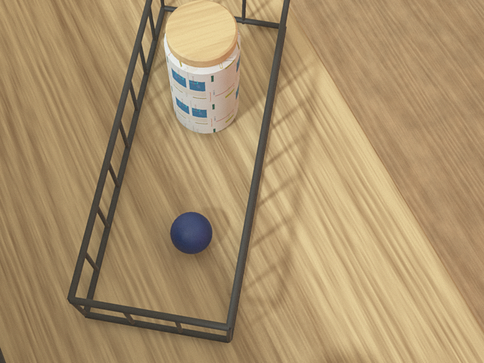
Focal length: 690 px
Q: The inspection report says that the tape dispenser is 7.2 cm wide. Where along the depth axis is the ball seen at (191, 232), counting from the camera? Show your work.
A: Real size ≈ 4.2 cm
Edge pixels: (170, 233), (212, 233)
Size in the image = 212 - 170 = 42 px
Distance from the camera = focal length · real size / size in the image = 690 · 4.2 / 42 = 69.0 cm
